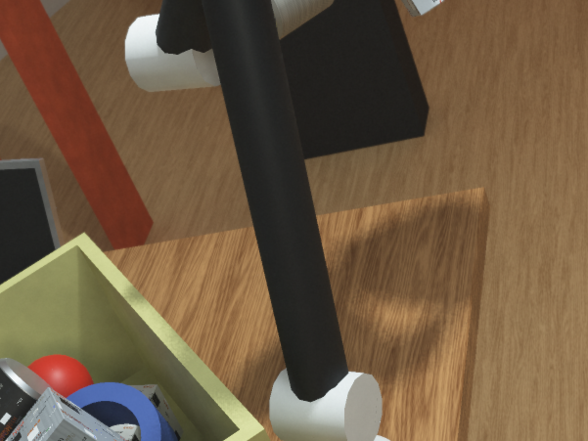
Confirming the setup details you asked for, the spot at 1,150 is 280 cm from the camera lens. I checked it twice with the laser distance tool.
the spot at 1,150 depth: 280 cm
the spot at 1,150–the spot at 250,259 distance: 200.7 cm
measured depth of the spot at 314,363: 62.1 cm
